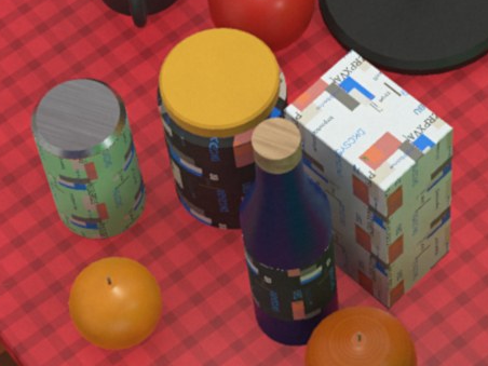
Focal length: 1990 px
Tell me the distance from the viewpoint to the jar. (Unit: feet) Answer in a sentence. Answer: Along the camera's viewing axis, the jar is 4.4 feet out.
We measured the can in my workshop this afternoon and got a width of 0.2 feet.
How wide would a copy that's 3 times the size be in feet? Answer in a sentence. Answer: That would be 0.6 feet.
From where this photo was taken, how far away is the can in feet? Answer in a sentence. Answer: The distance from the camera to the can is 4.2 feet.
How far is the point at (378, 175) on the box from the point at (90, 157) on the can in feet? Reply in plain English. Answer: Straight-line distance, the point at (378, 175) on the box to the point at (90, 157) on the can: 0.6 feet.
